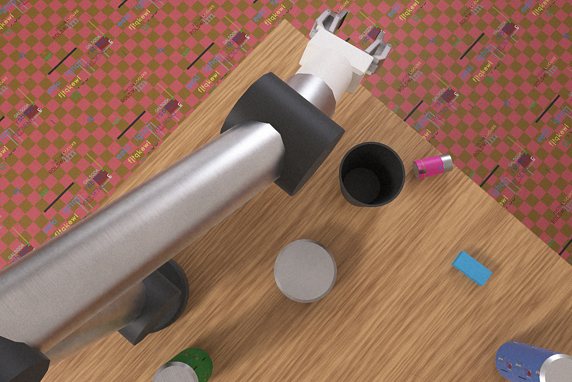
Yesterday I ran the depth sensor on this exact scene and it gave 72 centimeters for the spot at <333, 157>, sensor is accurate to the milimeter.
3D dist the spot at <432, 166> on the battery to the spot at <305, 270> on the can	21.6 centimeters
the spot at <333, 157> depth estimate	72 centimeters
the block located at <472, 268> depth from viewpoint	68.6 centimeters
